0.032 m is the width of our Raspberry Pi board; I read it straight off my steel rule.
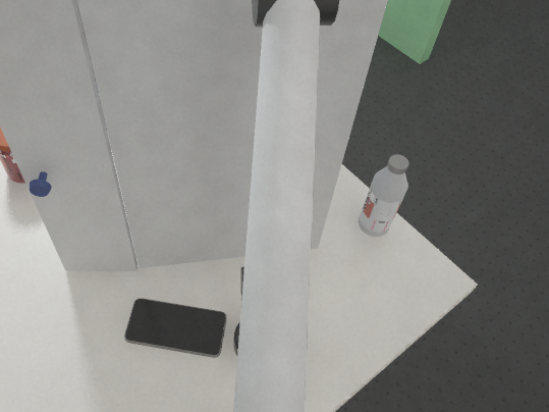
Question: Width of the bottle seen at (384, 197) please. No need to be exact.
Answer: approximately 0.05 m

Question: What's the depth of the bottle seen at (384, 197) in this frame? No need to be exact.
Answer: approximately 0.88 m

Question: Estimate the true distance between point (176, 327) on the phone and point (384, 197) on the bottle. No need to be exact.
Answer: approximately 0.39 m

